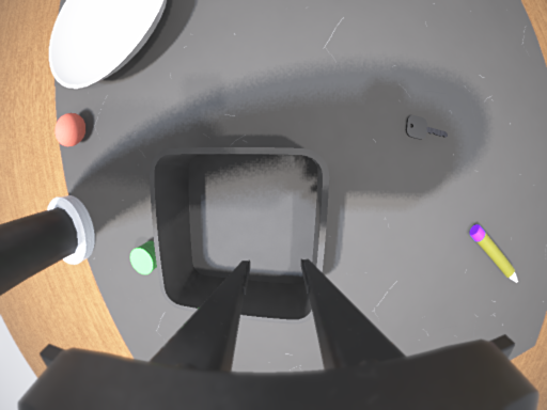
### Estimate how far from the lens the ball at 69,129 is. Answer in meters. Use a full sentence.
Seen from the camera, the ball at 69,129 lies at a depth of 0.212 m.

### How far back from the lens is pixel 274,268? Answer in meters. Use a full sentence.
Pixel 274,268 sits 0.242 m from the camera.

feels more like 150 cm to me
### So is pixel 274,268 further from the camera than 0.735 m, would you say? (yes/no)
no

